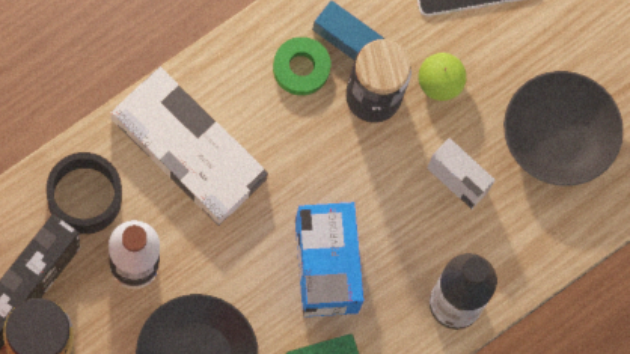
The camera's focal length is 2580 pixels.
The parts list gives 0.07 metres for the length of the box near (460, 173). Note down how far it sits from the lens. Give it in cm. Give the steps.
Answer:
Real size = 7.0 cm, as given
Edge pixels: (436, 151), (483, 195)
Size in the image = √((483 − 436)² + (195 − 151)²) = 64 px
Distance from the camera = focal length × real size / size in the image = 2580 × 7.0 / 64 = 282.2 cm
